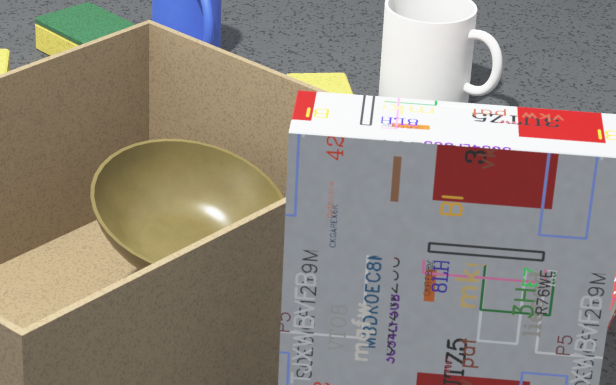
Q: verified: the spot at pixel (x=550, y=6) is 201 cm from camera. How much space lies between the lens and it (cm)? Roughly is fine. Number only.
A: 201
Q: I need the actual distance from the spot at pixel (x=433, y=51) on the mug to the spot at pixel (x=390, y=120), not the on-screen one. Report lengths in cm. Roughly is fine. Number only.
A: 68
